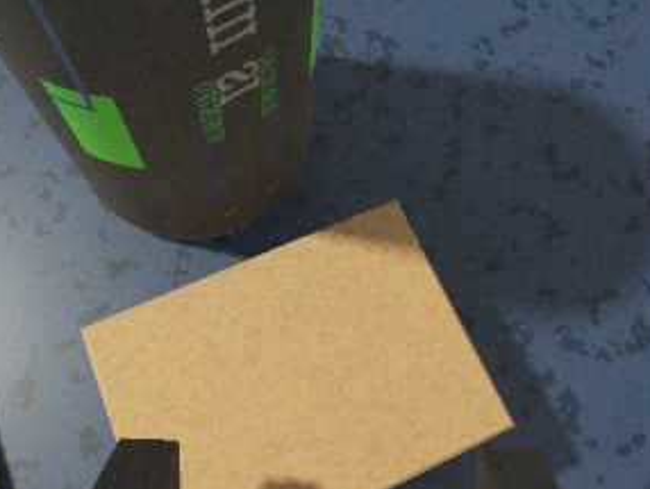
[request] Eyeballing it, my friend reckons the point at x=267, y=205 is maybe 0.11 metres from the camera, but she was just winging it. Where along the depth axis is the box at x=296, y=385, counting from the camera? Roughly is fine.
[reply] 0.14 metres
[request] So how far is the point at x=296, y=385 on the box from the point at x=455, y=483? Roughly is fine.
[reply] 0.05 metres
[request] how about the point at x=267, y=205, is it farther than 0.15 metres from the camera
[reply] yes
